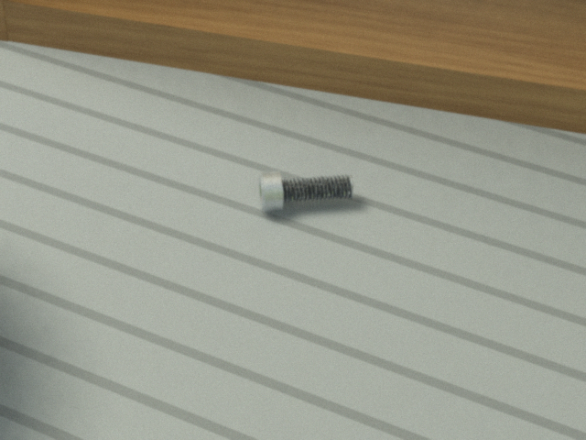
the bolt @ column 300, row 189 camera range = 457 millimeters.
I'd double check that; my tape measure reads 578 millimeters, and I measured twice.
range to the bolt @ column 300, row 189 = 578 millimeters.
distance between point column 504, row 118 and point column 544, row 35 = 46 millimeters.
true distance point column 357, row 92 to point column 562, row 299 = 155 millimeters.
